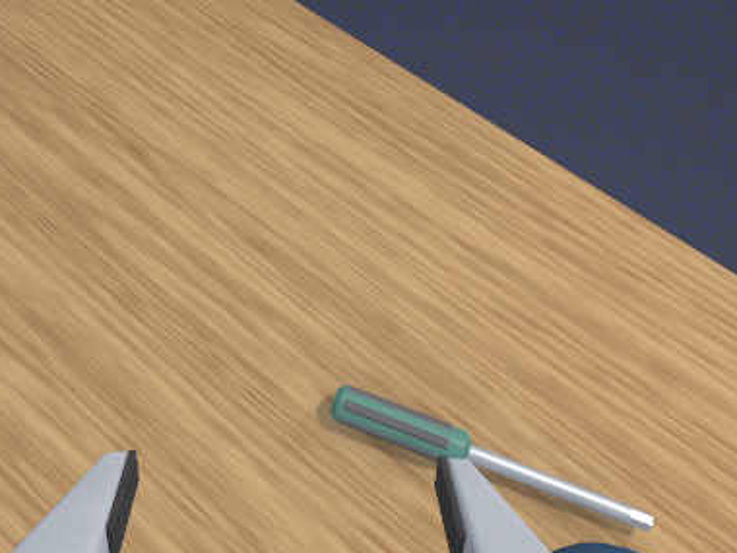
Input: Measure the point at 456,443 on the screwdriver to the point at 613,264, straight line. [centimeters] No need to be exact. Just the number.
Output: 15
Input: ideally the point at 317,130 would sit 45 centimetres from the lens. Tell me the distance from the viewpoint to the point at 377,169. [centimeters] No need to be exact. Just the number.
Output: 40
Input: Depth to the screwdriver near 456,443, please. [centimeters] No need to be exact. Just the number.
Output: 31
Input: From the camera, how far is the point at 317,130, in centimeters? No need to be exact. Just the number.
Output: 41
